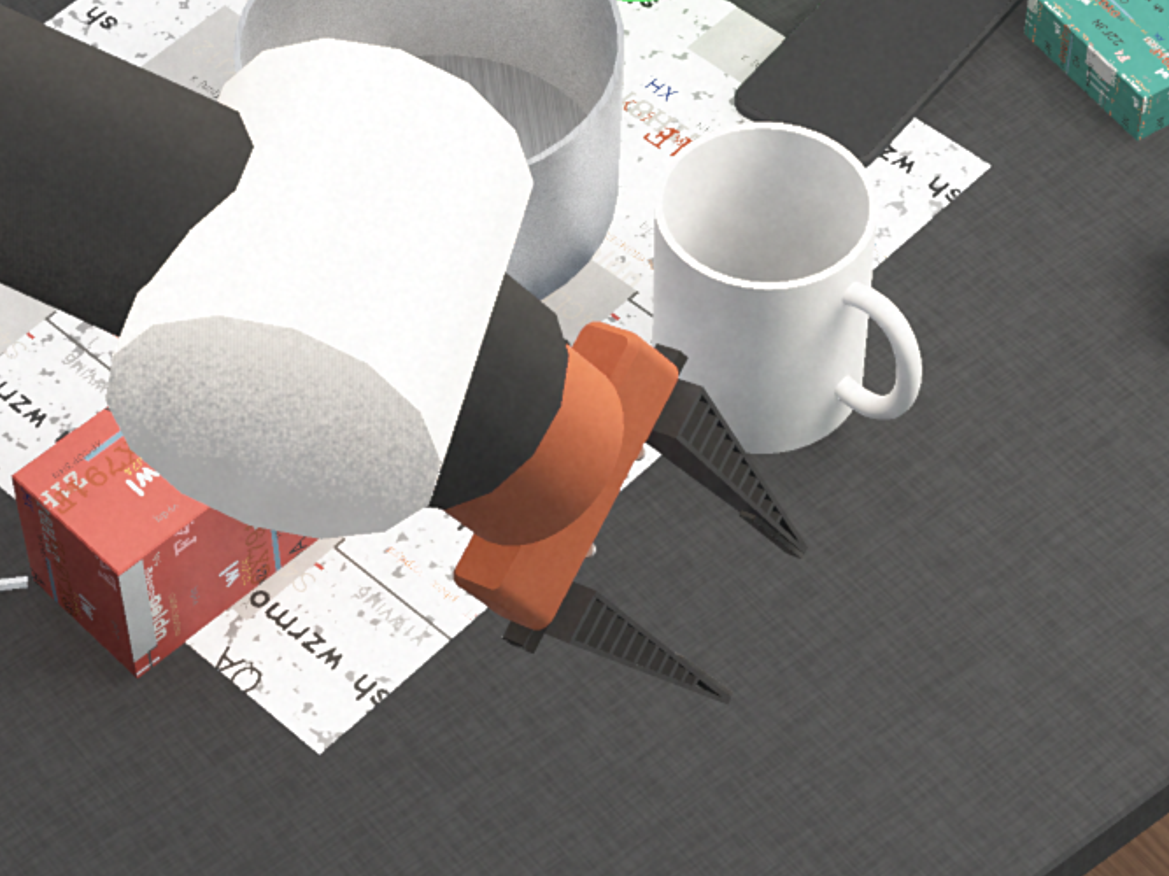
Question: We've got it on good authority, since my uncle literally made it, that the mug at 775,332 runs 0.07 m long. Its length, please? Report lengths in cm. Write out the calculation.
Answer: Actual size ≈ 7.0 cm (your figure)
Answer: 7.0 cm
